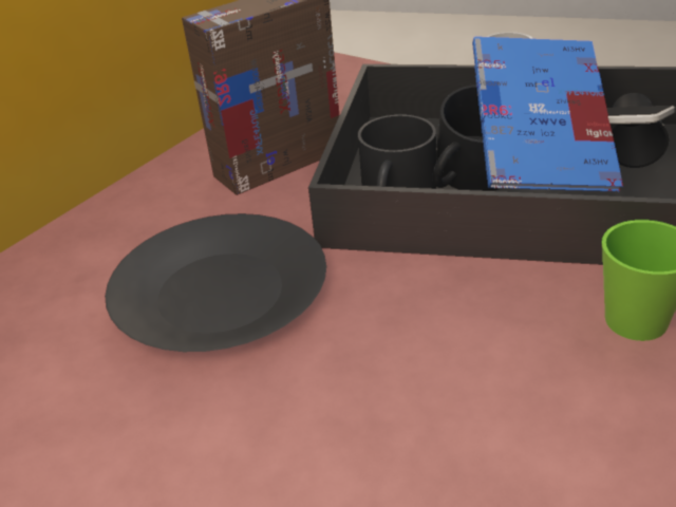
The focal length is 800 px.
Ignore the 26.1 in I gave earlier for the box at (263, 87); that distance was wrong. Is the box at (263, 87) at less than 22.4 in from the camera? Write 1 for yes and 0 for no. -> 0
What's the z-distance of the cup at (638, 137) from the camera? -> 37.3 in
